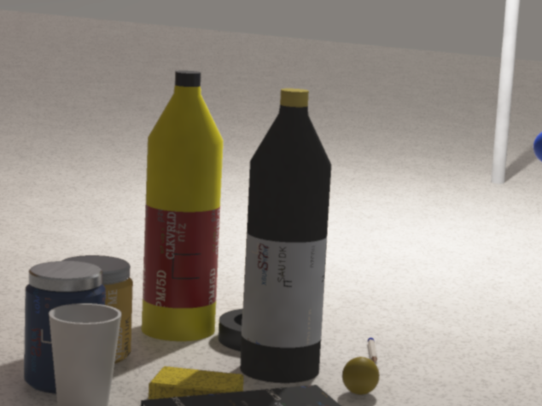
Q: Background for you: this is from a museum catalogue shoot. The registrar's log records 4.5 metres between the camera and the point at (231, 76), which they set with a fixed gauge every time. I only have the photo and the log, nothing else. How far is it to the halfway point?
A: That would be 2.25 metres.
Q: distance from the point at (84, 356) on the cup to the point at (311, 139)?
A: It comes to 0.33 metres.
